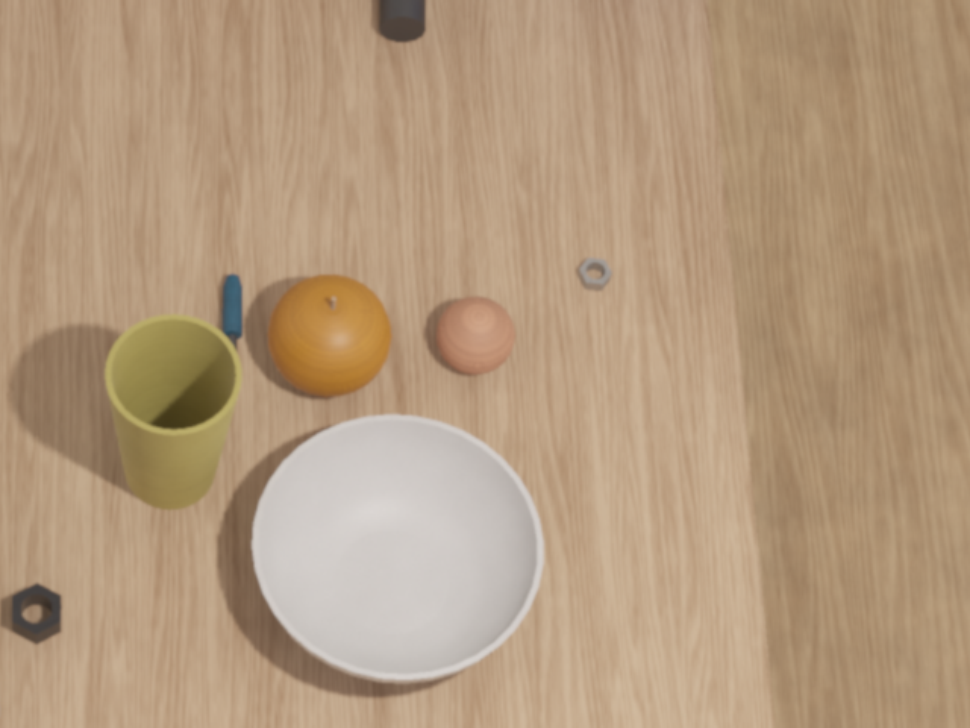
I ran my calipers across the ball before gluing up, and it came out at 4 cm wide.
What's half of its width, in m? 0.02
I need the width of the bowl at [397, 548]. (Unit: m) 0.15
